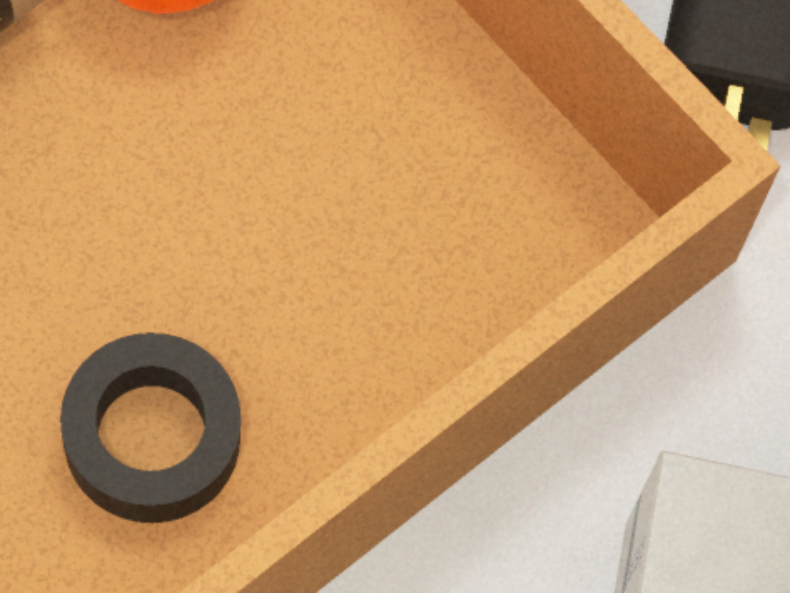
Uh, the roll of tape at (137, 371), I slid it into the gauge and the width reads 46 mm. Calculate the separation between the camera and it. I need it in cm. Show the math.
Real size = 4.6 cm (given)
Opposite edges: (60, 427), (239, 427)
Size in pixels = 239 - 60 = 179 px
Focal length: about 2880 px
Distance = focal length * real size / size in pixels = 2880 * 4.6 / 179 = 74.0 cm
